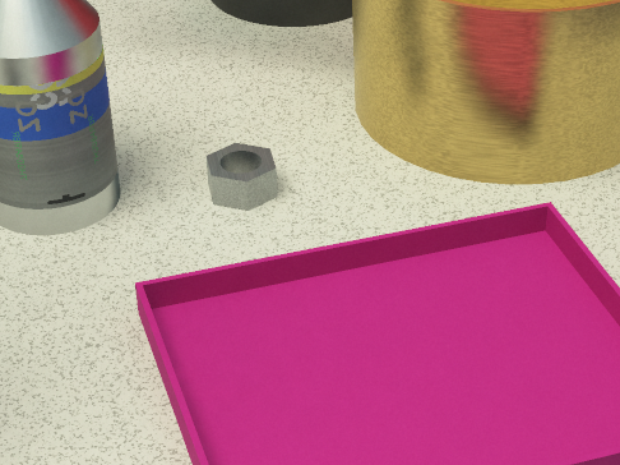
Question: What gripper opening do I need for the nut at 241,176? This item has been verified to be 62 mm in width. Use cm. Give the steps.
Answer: True size: about 6.2 cm (from the question)
There's nothing to calculate: the width is 6.2 cm.
